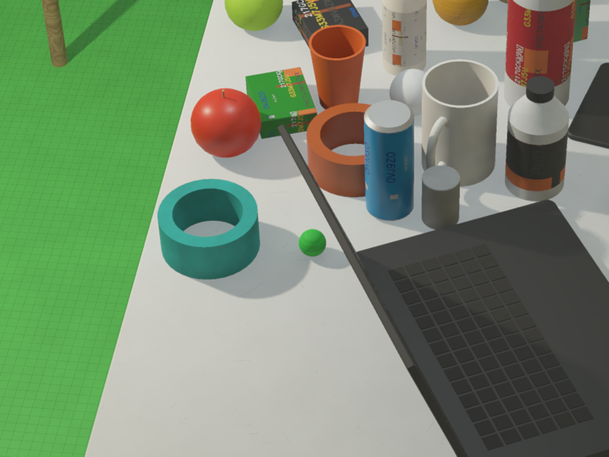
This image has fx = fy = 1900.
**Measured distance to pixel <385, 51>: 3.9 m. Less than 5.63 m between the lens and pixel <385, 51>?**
yes

